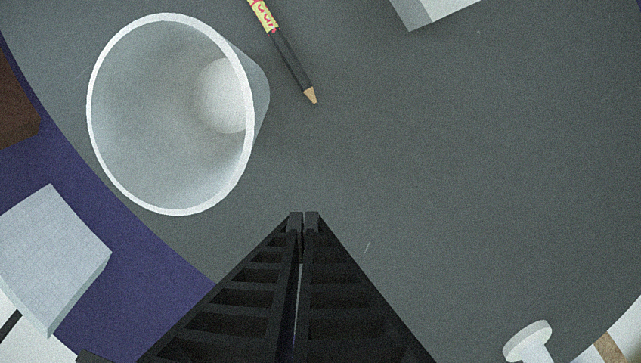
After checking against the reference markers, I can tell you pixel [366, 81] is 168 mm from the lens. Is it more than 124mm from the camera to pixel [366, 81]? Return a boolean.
true

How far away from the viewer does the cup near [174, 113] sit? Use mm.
151

